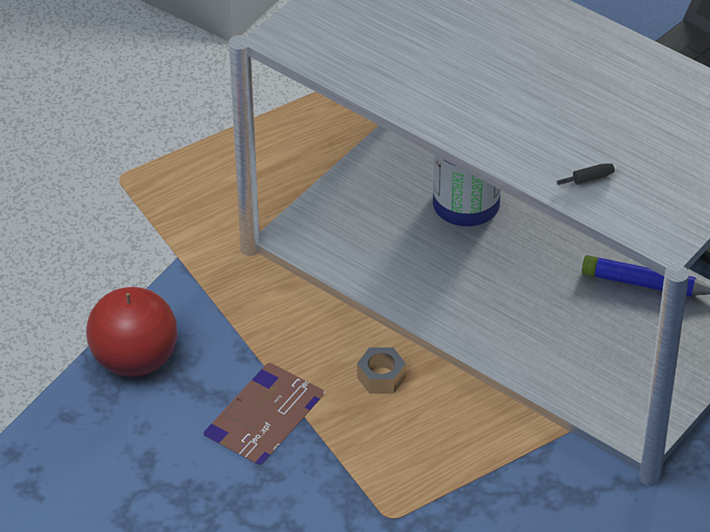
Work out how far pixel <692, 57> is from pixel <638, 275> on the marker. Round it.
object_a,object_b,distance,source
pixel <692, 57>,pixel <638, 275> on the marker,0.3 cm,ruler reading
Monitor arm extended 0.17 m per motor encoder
About 0.3 m, going by the photo. Is 0.3 cm a typo?

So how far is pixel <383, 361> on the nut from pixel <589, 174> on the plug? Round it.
0.3 m

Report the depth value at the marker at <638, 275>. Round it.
1.9 m

